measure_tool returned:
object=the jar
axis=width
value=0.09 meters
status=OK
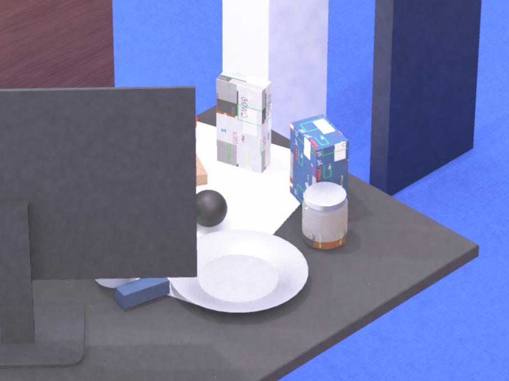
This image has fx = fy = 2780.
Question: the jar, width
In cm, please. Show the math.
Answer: Physical span = 9.0 cm (from the question)
So the width is 9.0 cm.
